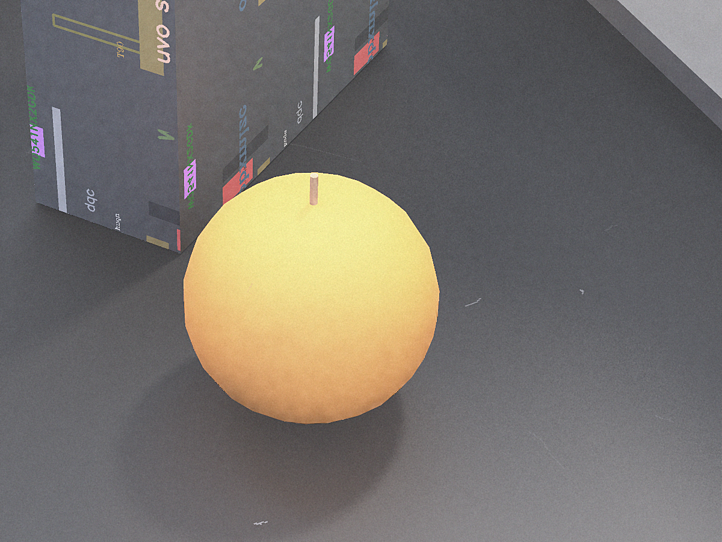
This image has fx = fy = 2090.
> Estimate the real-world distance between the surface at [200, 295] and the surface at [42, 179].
about 13.4cm
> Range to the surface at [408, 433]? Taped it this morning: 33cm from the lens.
33cm
